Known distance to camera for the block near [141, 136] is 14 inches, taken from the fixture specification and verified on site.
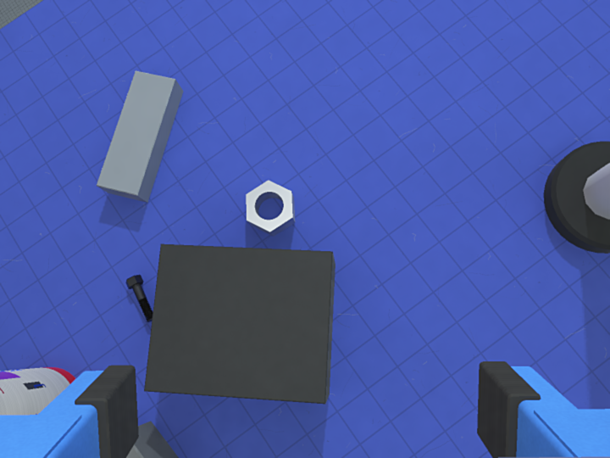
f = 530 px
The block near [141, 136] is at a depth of 14 inches.
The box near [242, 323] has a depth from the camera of 11.5 inches.
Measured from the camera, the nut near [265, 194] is 13.7 inches away.
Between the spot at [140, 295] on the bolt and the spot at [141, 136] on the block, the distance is 4.1 inches.
